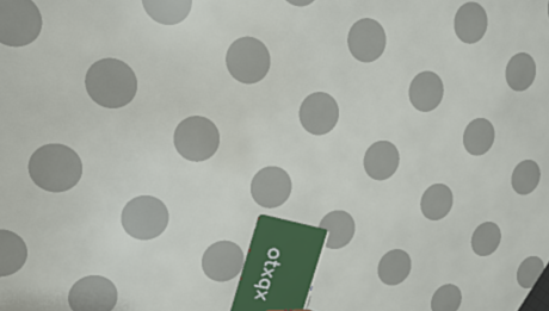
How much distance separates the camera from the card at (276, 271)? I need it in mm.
300 mm
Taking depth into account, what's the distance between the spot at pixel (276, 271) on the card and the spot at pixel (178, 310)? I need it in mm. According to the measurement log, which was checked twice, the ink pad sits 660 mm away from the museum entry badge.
70 mm
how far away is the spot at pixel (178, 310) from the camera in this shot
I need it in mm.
284 mm
